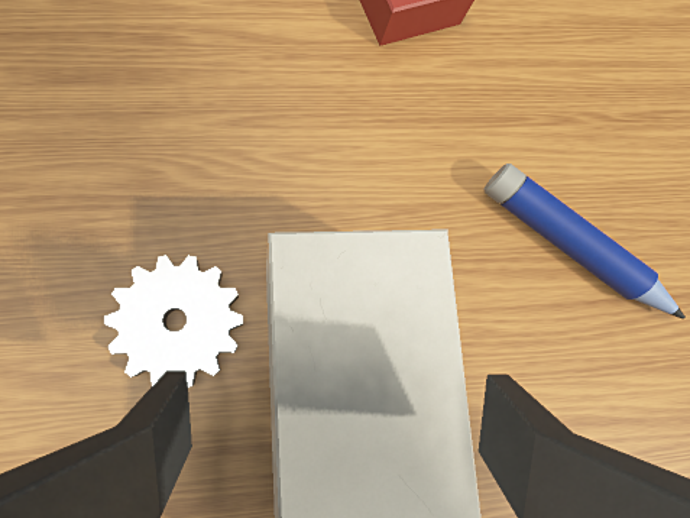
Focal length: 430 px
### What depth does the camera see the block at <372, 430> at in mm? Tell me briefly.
Approximately 126 mm.

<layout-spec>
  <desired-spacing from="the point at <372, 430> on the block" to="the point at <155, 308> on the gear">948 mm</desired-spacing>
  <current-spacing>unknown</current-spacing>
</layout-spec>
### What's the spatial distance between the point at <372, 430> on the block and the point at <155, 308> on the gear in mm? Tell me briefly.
Straight line: 95 mm.

